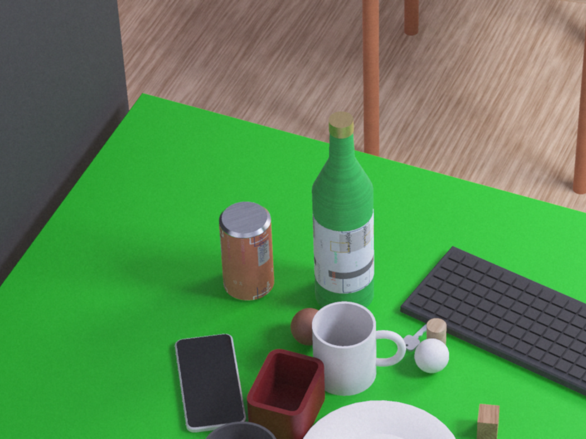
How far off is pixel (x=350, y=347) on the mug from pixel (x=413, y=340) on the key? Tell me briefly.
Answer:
Straight line: 0.5 feet.
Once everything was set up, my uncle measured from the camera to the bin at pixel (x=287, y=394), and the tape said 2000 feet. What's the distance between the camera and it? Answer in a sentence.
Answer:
Roughly 8.9 feet. The 2000 feet figure must have the wrong number or unit.
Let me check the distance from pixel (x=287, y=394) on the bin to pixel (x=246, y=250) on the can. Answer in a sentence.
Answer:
I'd say 0.6 feet.
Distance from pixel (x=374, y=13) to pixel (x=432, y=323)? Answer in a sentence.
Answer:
It comes to 3.6 feet.
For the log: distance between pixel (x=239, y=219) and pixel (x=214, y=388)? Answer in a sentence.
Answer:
It comes to 0.7 feet.
